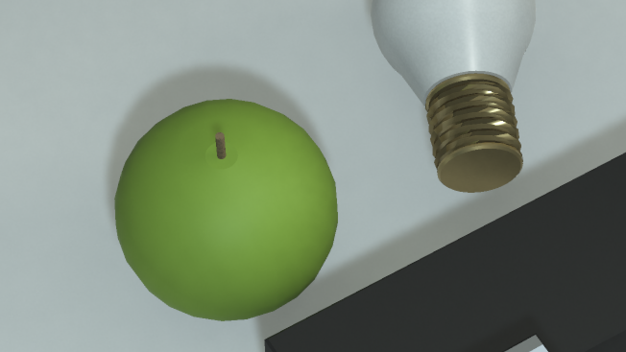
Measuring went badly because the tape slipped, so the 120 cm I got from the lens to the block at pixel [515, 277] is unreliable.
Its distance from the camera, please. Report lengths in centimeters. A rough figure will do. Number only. 104
